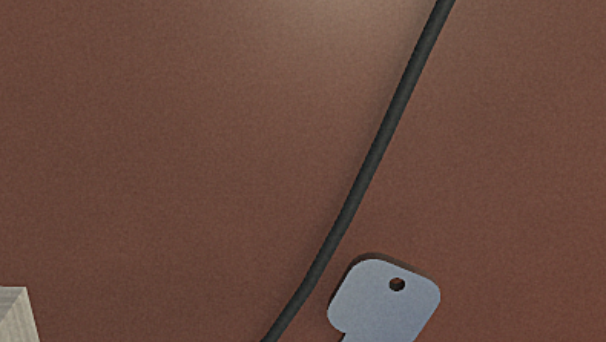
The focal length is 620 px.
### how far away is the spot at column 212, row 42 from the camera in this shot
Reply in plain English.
The spot at column 212, row 42 sits 129 mm from the camera.

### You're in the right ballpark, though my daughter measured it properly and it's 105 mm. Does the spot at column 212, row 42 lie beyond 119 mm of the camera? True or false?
false

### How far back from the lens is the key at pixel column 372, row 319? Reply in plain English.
The distance between the lens and the key at pixel column 372, row 319 is 127 mm.

